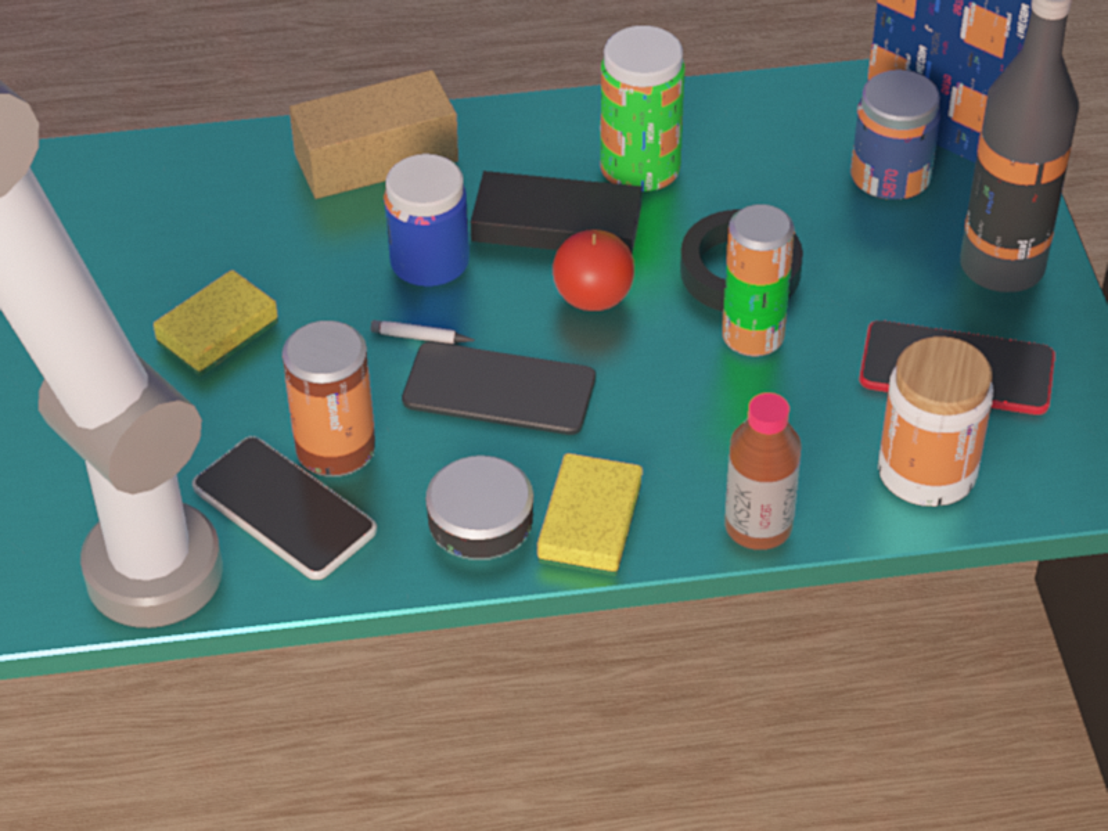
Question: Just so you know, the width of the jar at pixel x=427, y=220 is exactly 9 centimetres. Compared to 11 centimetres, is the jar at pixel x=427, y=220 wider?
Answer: No.

